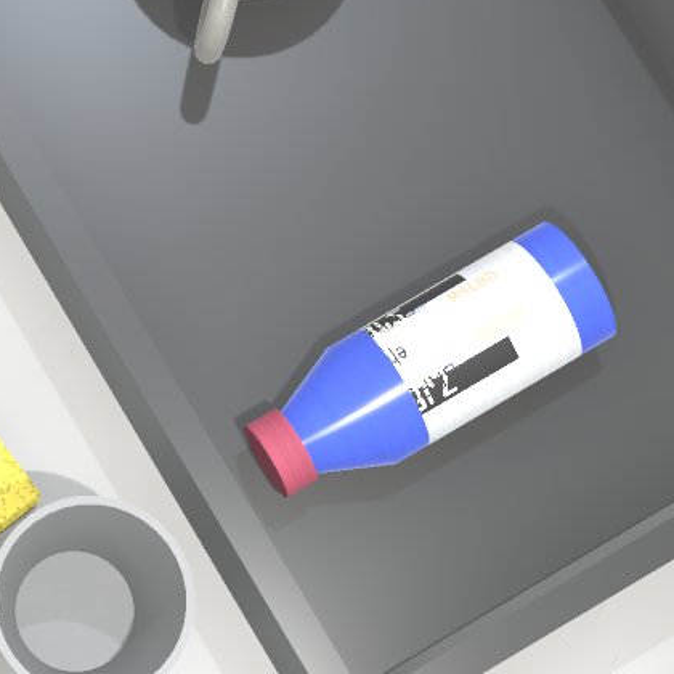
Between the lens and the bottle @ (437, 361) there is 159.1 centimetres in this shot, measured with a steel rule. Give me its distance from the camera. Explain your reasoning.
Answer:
Depth ≈ 159.1 cm (from the question)
Answer: 159.1 cm
